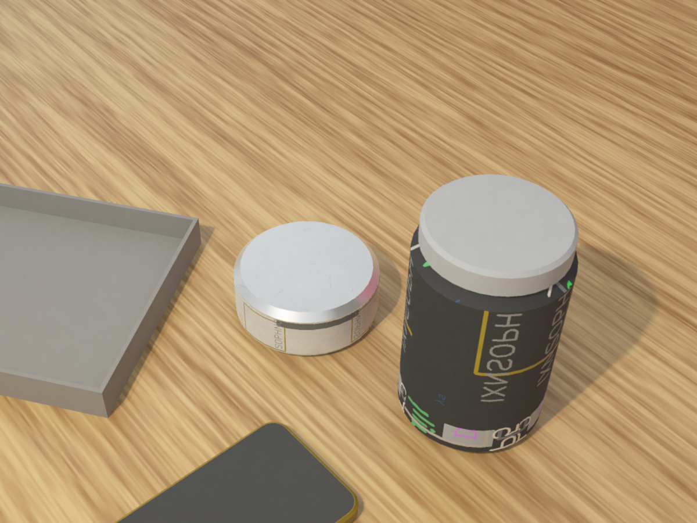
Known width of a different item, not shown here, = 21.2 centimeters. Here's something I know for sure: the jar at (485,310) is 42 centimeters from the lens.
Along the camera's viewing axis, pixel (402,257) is 60.7 centimeters out.
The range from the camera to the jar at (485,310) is 42 centimeters.
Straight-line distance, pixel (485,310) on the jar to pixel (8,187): 35.3 centimeters.
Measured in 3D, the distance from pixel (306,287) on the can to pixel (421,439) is 10.6 centimeters.
